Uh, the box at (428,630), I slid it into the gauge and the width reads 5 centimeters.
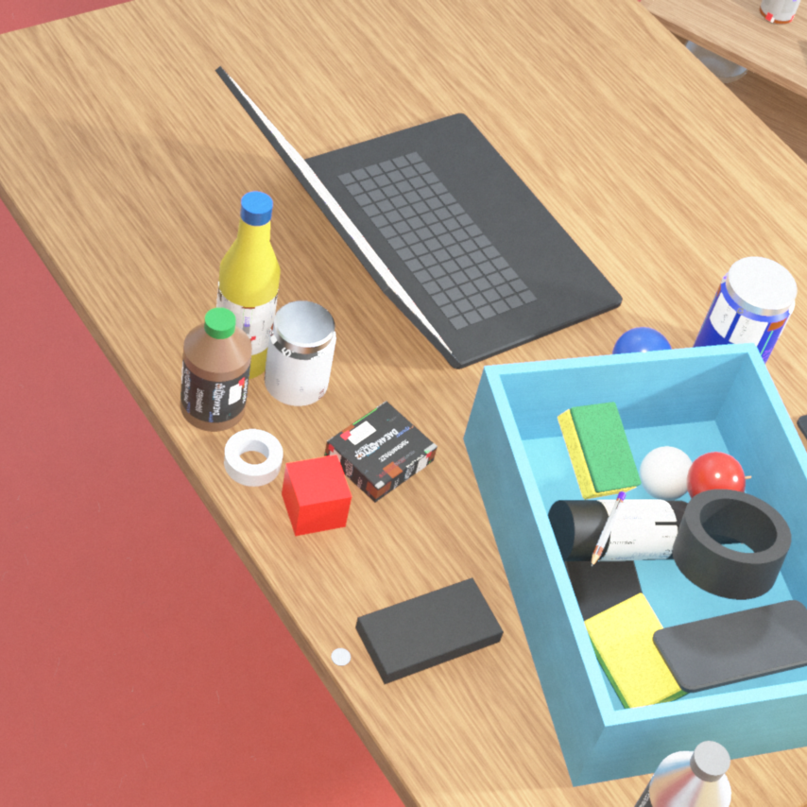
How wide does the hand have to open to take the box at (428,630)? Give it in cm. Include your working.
Actual span ≈ 5.0 cm, as given
No estimate is needed, so the answer is 5.0 cm.
